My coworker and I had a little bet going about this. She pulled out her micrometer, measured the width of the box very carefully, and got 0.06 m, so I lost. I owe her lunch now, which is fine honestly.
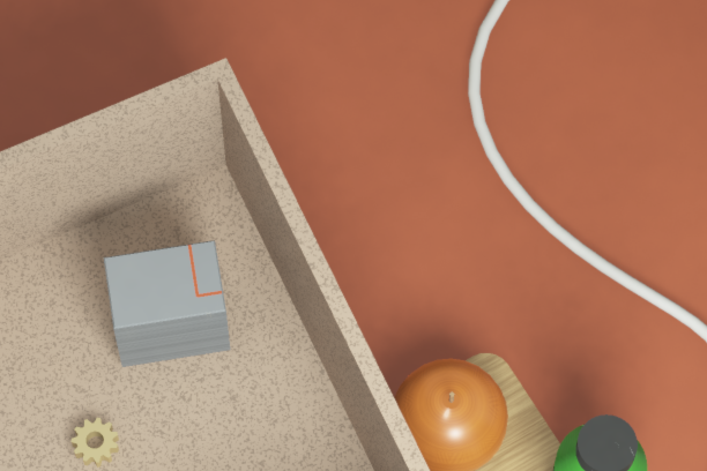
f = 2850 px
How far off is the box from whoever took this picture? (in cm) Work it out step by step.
Physical size: about 6.0 cm (as stated)
Edges: (111, 312), (223, 295)
Apparent size = sqrt((223 - 111)^2 + (312 - 295)^2) = 113 px
Depth = focal length * physical size / apparent size = 2850 * 6.0 / 113 = 151.3 cm
